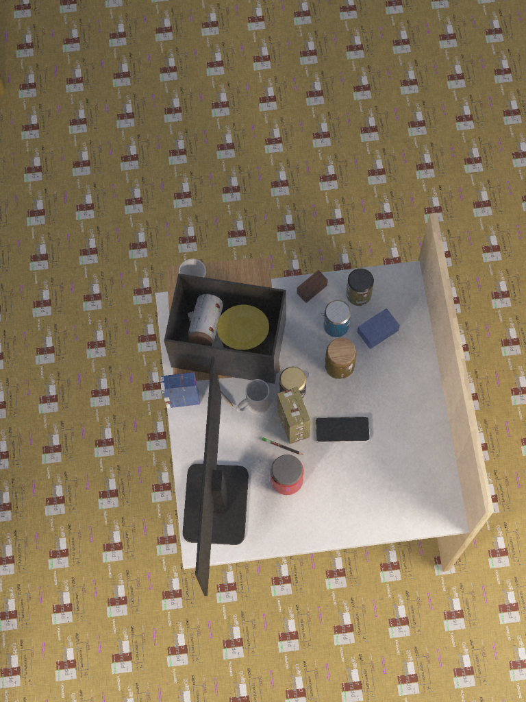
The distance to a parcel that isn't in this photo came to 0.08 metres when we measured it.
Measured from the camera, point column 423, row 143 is 4.37 metres away.
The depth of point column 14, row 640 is 3.81 metres.
